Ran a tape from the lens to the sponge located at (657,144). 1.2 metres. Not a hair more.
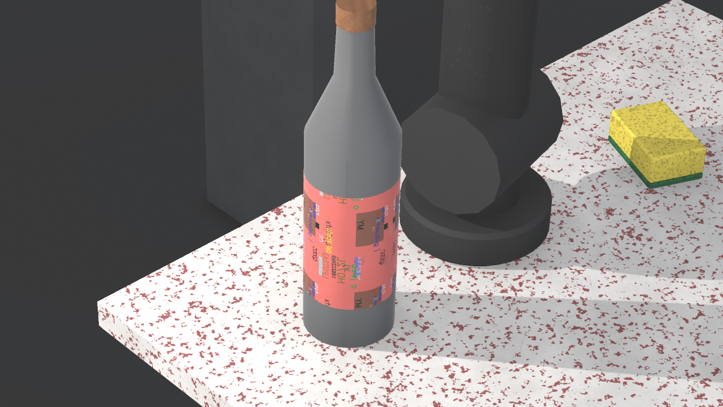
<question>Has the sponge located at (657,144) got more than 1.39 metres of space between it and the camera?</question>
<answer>No.</answer>
